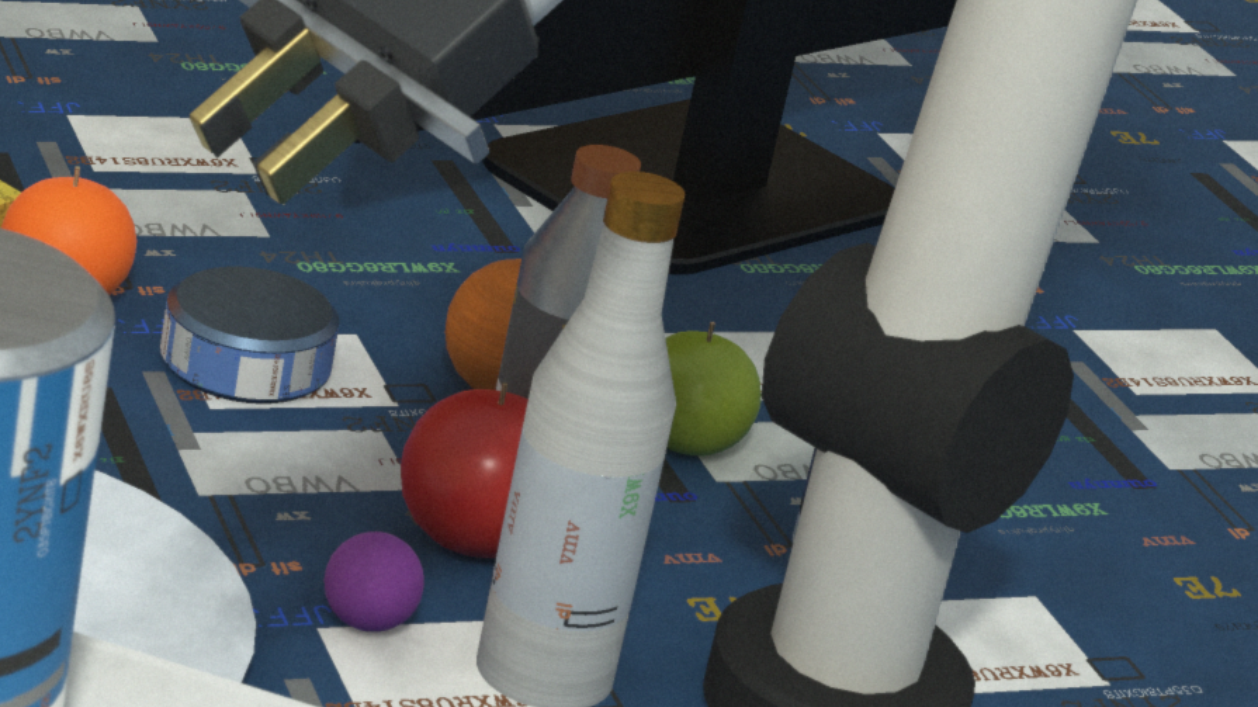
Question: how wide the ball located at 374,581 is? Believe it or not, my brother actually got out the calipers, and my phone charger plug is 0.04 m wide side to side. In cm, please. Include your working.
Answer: Depth ~ 130.1 cm
Opposite edges: (339, 547), (409, 617)
Size in pixels = sqrt((409 - 339)**2 + (617 - 547)**2) = 99 px
Focal length ~ 3060 px
Physical size = depth * size in pixels / focal length = 130.1 * 99 / 3060 = 4.2 cm
